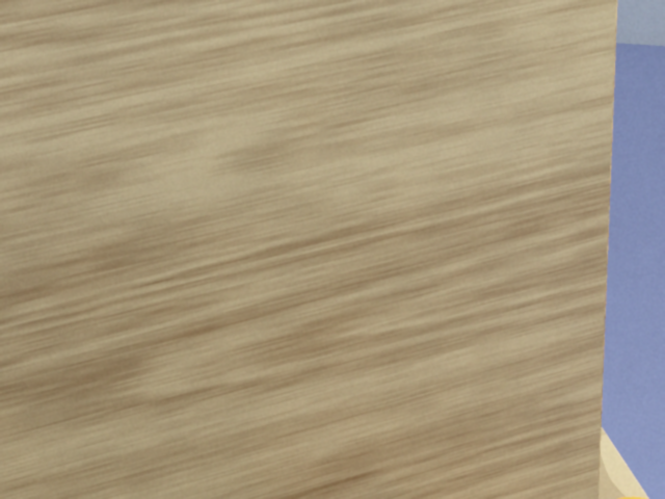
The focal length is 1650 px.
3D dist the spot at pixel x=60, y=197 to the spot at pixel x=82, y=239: 23 millimetres
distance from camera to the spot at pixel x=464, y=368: 818 millimetres
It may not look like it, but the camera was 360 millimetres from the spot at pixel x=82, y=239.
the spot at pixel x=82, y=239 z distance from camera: 360 millimetres
